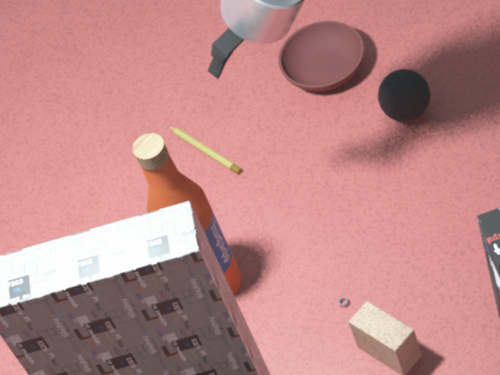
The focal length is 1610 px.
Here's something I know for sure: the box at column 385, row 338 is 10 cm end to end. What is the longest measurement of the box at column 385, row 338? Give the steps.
Actual size: about 10.0 cm (your figure)
There's nothing to calculate: the length is 10.0 cm.
